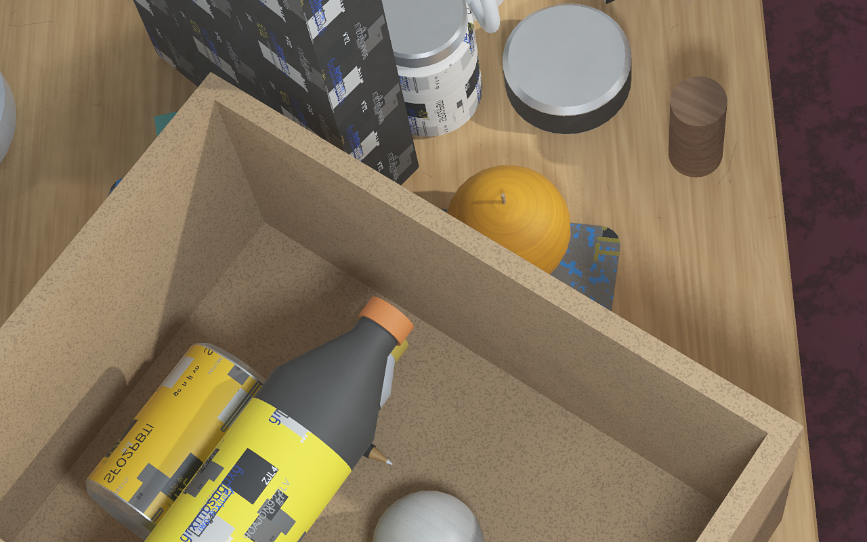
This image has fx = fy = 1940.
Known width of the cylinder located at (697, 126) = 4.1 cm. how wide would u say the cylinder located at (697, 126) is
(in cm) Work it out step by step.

Actual size = 4.1 cm, as given
Answer: 4.1 cm
